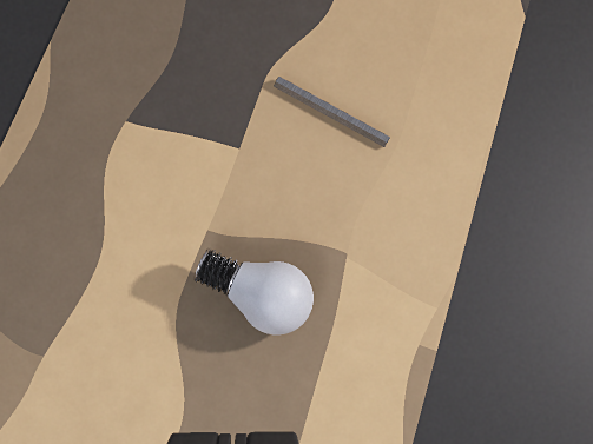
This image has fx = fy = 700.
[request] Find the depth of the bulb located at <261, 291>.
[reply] 29.6 cm
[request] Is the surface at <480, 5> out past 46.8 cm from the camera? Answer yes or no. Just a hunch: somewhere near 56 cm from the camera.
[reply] no
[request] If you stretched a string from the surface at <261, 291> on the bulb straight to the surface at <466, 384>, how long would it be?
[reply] 10.7 cm
